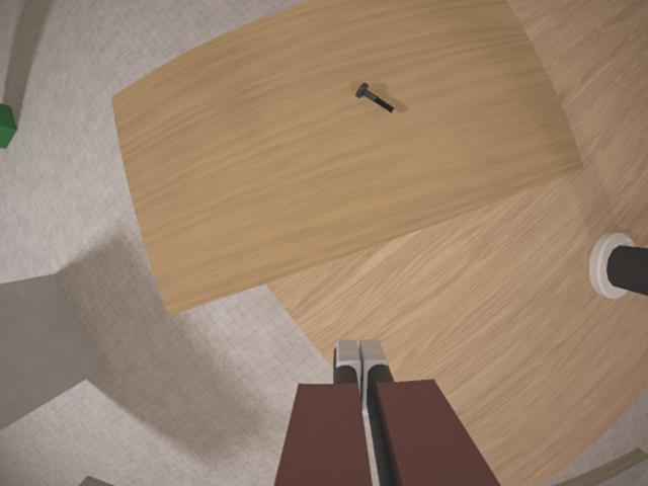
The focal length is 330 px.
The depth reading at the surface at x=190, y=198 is 37.3 centimetres.
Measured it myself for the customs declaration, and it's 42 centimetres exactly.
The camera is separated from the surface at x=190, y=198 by 42 centimetres.
